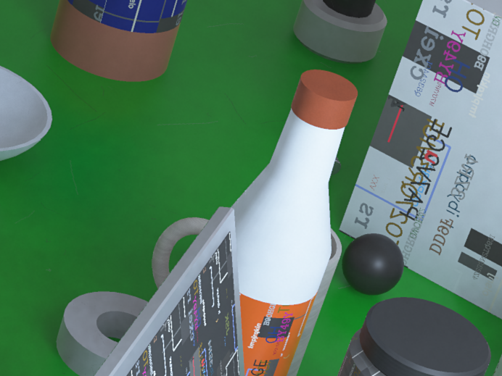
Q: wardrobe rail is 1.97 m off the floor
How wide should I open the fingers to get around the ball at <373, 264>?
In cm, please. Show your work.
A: Depth ≈ 132.7 cm
Edge pixels: (351, 286), (394, 243)
Apparent size = √((394 - 351)² + (286 - 243)²) = 61 px
Focal length ≈ 2090 px
Real size = depth · apparent size / focal length = 132.7 · 61 / 2090 = 3.9 cm
